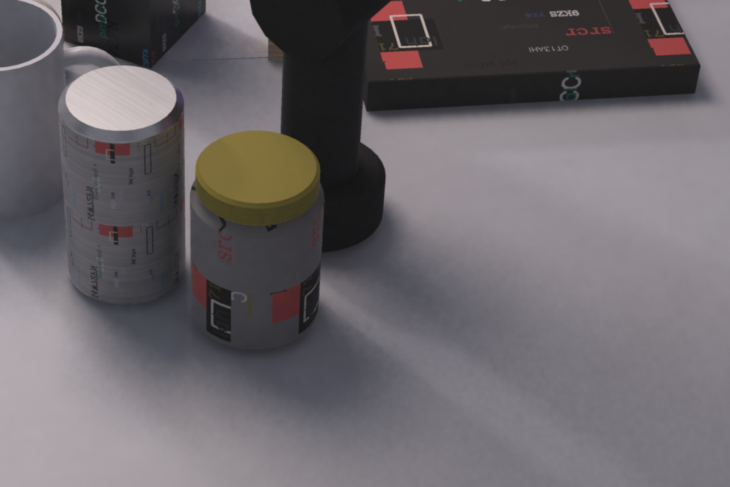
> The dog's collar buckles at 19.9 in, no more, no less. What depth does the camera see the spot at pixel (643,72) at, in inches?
48.1 in
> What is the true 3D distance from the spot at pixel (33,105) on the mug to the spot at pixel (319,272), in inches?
7.4 in
